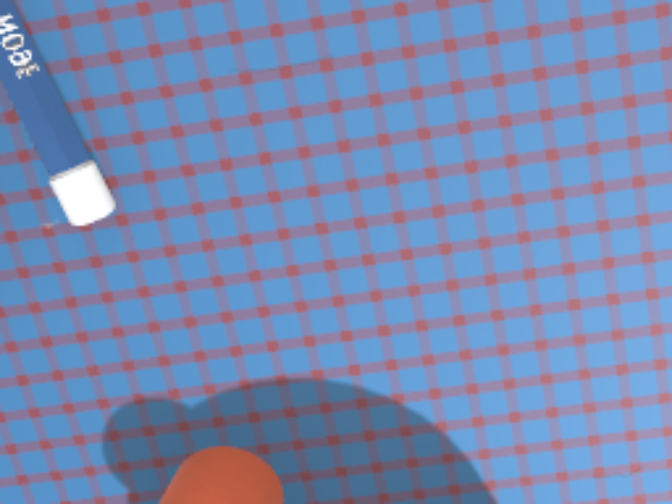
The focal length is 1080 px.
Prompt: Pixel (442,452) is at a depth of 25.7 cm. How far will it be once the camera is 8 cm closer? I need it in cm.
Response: 17.7

